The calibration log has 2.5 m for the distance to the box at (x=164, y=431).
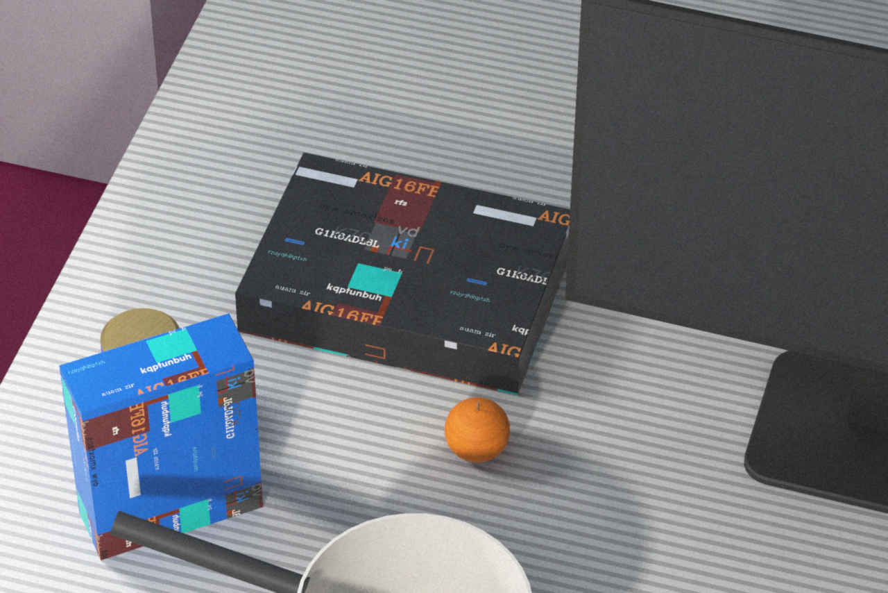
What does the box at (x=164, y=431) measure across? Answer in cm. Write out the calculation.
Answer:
Depth = 250.0 cm (from the question)
Opposite edges: (73, 464), (256, 408)
Span in the image = sqrt((256 - 73)^2 + (464 - 408)^2) = 191 px
Focal length: about 2840 px
Physical span = depth * span in the image / focal length = 250.0 * 191 / 2840 = 16.8 cm
